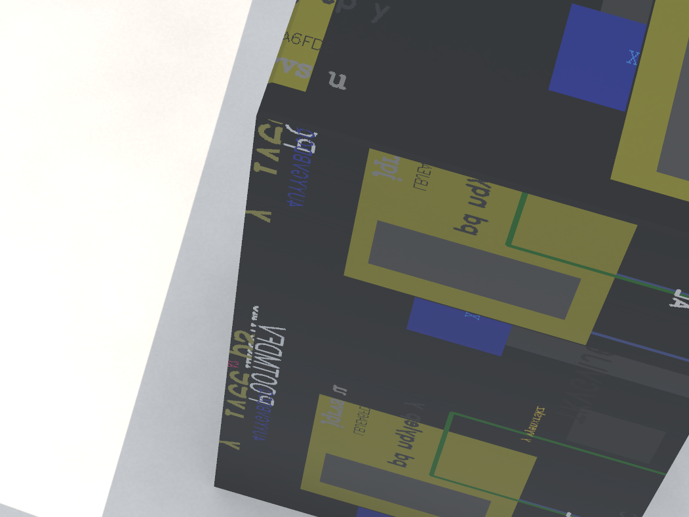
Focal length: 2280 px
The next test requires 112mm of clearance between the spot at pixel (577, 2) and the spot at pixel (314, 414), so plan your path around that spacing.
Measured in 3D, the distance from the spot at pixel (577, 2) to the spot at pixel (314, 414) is 121mm.
